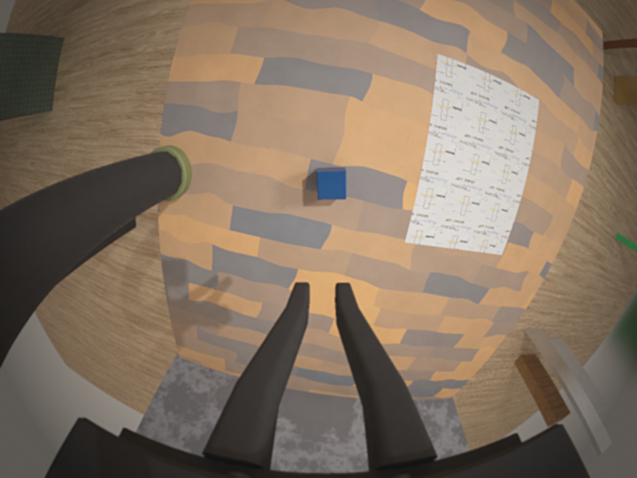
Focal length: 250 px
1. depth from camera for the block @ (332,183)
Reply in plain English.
Seen from the camera, the block @ (332,183) lies at a depth of 30.9 centimeters.
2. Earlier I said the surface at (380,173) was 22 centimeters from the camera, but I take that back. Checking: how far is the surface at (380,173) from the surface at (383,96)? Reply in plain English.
From the surface at (380,173) to the surface at (383,96) it is 10.9 centimeters.
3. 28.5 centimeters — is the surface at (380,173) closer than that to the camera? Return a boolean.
False
